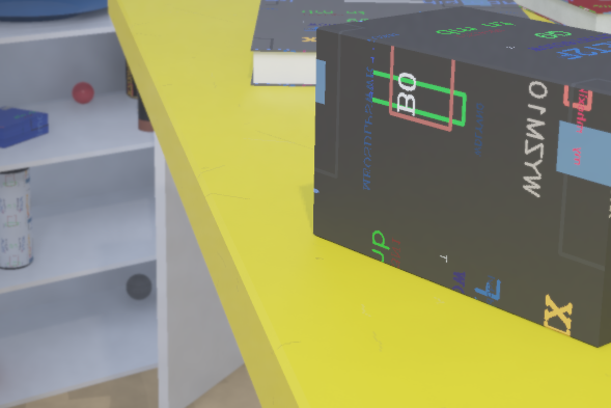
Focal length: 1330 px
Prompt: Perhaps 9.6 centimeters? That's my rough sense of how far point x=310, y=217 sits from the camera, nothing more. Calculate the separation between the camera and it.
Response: 47.5 centimeters

